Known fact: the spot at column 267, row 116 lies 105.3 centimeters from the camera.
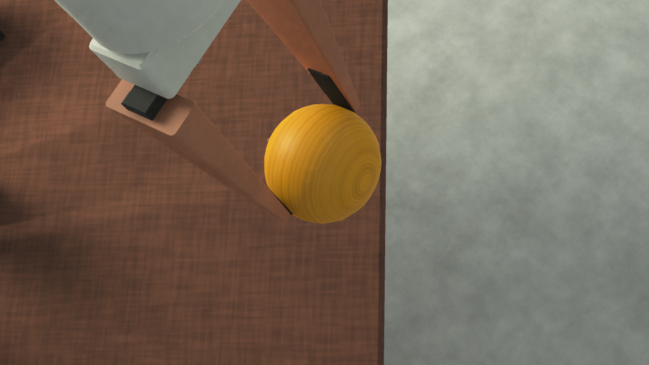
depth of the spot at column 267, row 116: 105.3 centimeters
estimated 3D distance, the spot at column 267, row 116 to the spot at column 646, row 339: 111.4 centimeters
